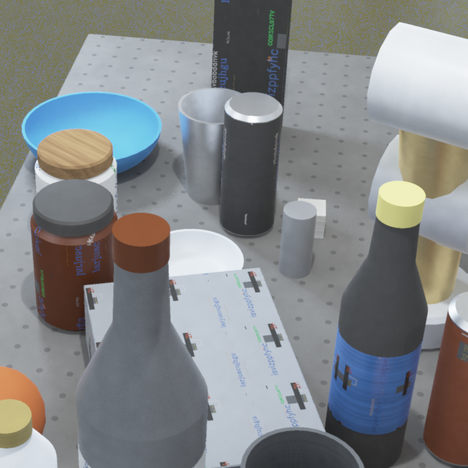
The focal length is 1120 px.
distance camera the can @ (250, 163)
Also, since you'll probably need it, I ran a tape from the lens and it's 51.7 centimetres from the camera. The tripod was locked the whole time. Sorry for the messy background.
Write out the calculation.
Distance from the camera = 51.7 cm (from the question)
No estimate is needed, so the answer is 51.7 cm.
